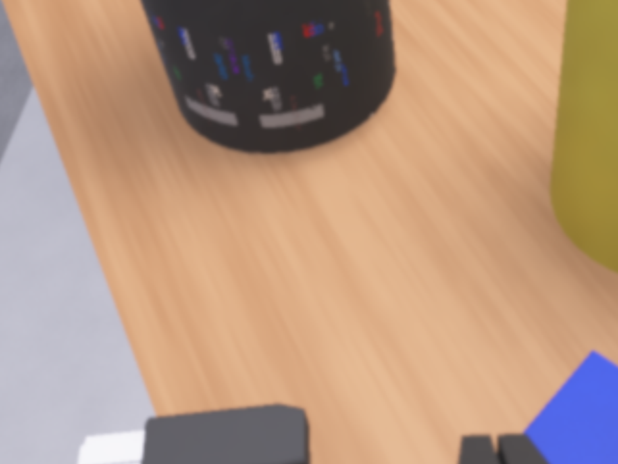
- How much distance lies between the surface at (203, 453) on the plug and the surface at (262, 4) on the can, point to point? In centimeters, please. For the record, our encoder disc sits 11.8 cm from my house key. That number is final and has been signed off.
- Straight line: 11.4 cm.
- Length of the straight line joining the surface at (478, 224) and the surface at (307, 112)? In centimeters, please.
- Straight line: 6 cm.
